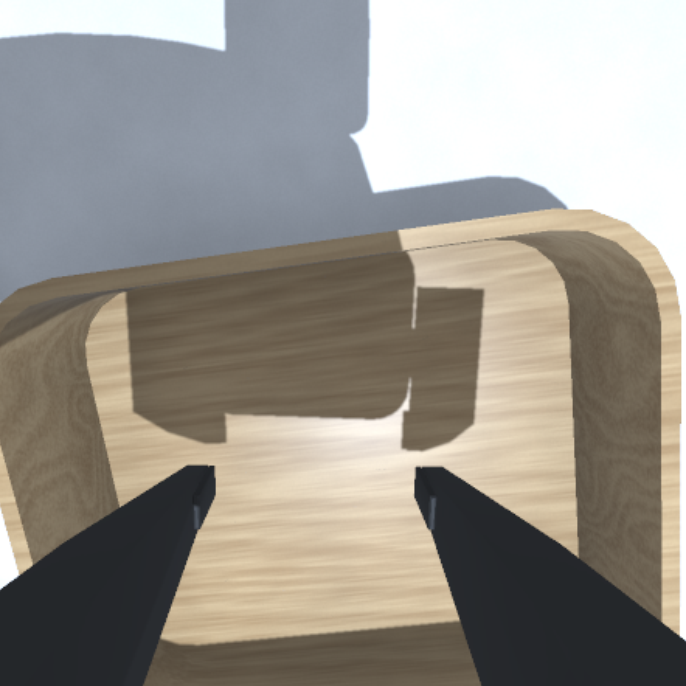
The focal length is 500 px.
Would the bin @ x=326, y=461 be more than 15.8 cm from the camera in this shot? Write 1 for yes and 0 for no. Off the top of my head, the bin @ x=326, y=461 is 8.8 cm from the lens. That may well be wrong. 1
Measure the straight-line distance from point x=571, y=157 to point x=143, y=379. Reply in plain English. About 17 cm apart.
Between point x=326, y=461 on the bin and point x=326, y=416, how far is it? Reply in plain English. My estimate is 1.8 cm.
